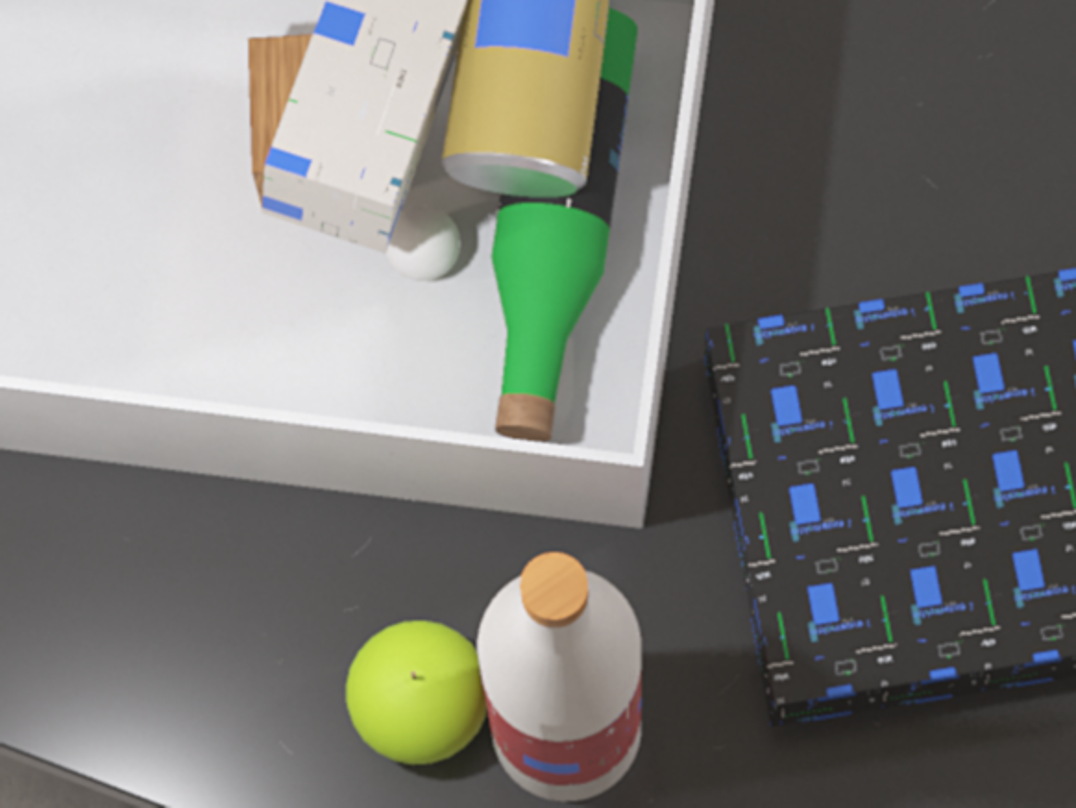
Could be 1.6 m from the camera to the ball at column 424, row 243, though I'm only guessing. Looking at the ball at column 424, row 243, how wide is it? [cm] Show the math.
Depth ≈ 204.2 cm
Endpoints: (395, 233), (457, 255)
Size in pixels = √((457 − 395)² + (255 − 233)²) = 66 px
Focal length ≈ 3900 px
Actual size = depth × size in pixels / focal length = 204.2 × 66 / 3900 = 3.5 cm
